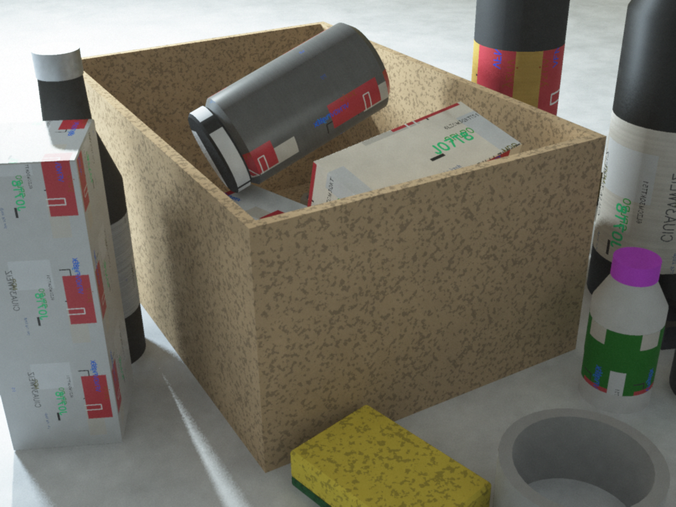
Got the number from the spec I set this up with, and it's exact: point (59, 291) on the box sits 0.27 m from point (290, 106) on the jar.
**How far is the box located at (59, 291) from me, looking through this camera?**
Depth: 0.606 m.

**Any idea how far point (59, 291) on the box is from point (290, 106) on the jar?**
0.27 m

